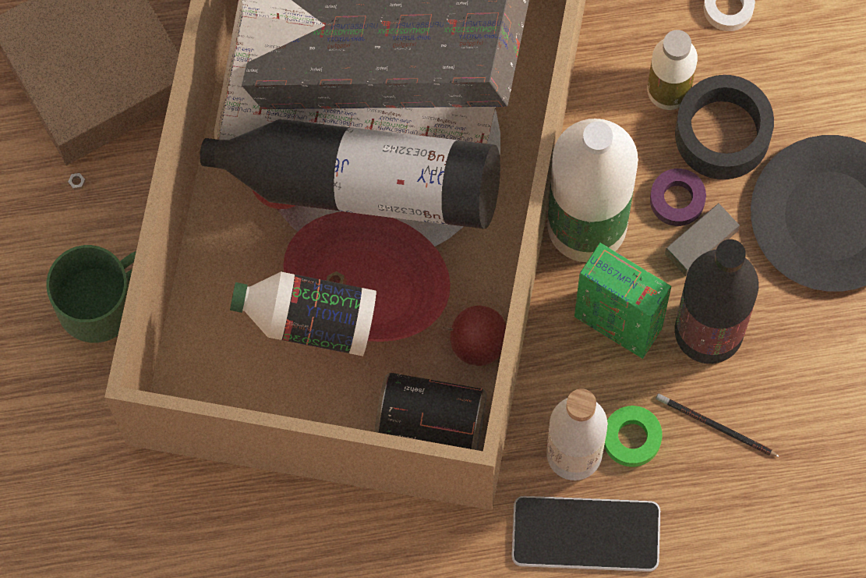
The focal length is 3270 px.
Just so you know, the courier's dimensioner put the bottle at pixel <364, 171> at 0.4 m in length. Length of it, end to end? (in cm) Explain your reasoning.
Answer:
Actual span = 40.0 cm, as given
There's nothing to calculate: the length is 40.0 cm.
